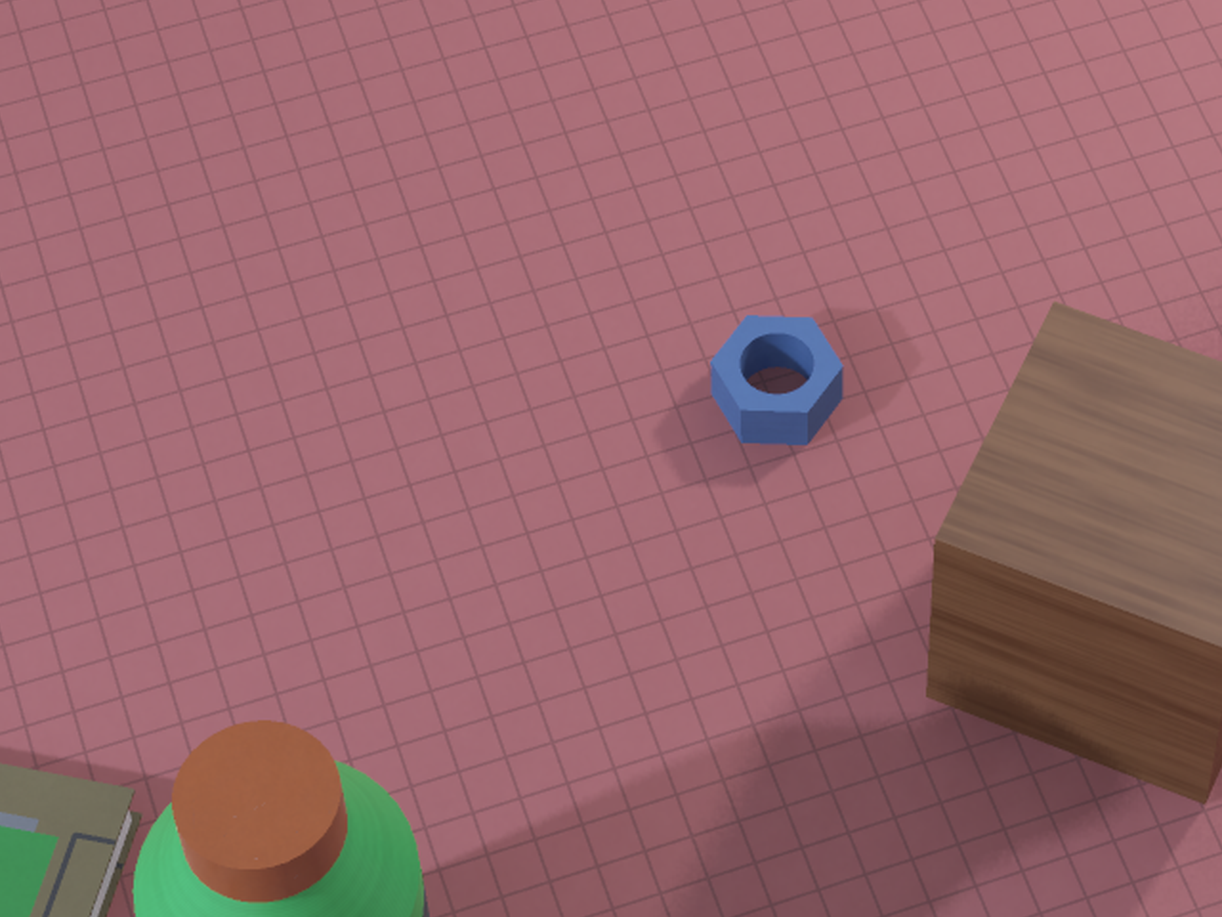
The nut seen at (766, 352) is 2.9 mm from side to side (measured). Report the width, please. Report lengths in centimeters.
That 2.9 mm doesn't fit this picture. I'd estimate 2.9cm.
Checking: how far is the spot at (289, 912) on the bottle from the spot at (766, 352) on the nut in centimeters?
Around 21.7cm.
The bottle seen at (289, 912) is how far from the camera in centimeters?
Around 69.4cm.
